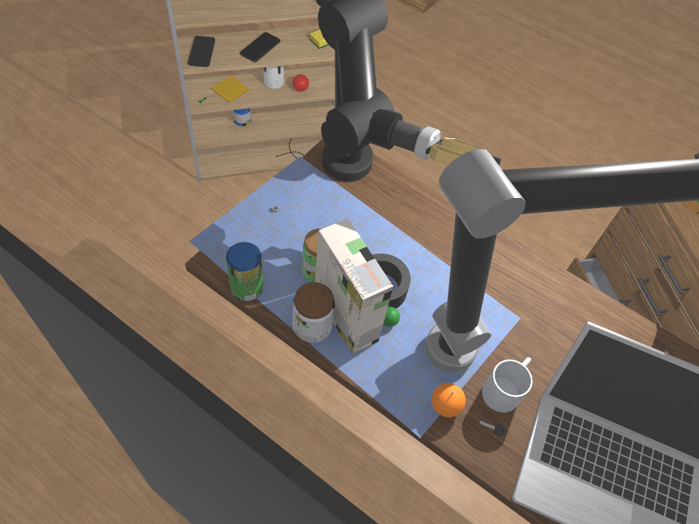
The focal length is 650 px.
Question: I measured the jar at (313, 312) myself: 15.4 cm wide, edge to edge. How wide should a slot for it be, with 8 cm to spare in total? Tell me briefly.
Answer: Going by the figure you gave, it's 23.4 cm.

